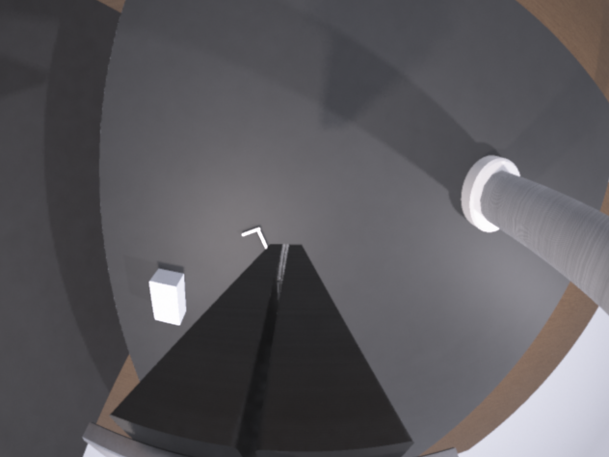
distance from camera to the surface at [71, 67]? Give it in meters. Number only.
0.343
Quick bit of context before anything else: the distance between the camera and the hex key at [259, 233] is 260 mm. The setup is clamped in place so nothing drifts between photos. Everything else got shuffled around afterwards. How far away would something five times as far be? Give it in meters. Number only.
1.3
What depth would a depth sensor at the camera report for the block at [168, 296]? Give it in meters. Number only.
0.256
